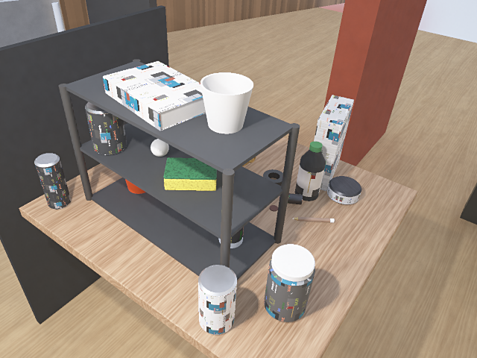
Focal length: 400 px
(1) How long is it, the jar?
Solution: 0.149 meters
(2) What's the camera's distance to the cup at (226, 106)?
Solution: 0.659 meters
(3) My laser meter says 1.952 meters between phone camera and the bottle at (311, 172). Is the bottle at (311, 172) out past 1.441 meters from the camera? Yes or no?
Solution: yes
